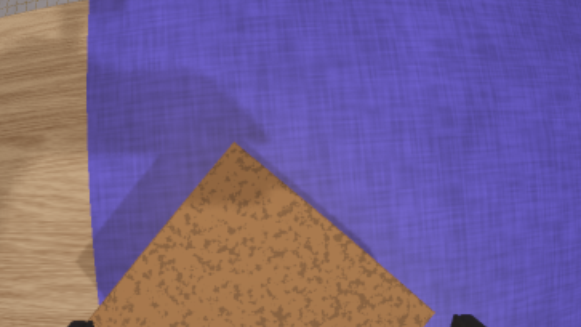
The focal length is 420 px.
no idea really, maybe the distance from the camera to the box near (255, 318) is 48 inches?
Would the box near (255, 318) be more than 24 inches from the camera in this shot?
nope
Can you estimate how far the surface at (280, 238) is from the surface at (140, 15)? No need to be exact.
Going straight from the surface at (140, 15) to the surface at (280, 238) covers 7 inches.
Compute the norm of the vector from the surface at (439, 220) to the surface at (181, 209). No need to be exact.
As the crow flies, the surface at (439, 220) to the surface at (181, 209) is 7 inches.
